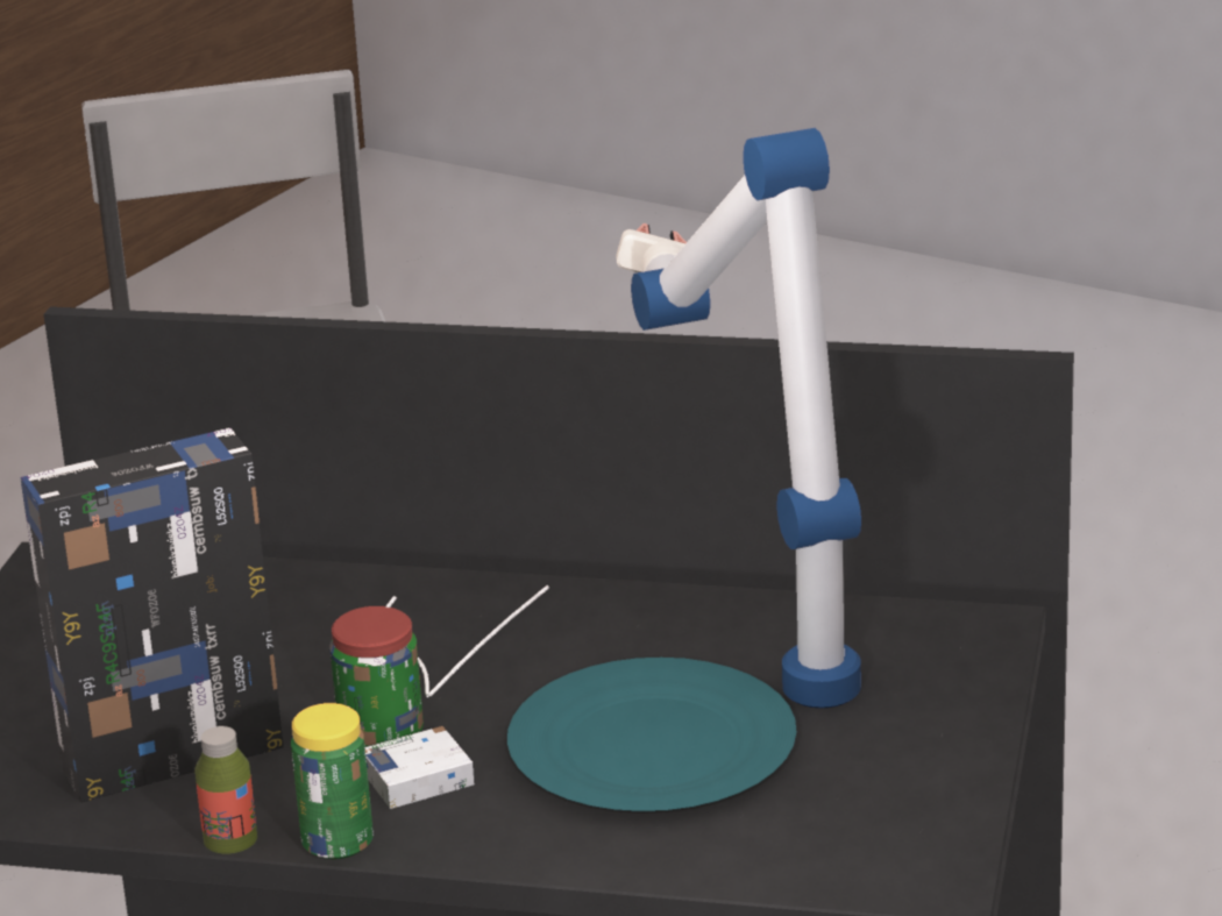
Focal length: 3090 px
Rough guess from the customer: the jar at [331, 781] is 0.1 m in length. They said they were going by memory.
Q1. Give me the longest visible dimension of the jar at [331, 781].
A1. 0.13 m

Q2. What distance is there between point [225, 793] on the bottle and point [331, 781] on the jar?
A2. 0.1 m

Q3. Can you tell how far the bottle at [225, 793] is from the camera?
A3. 2.67 m

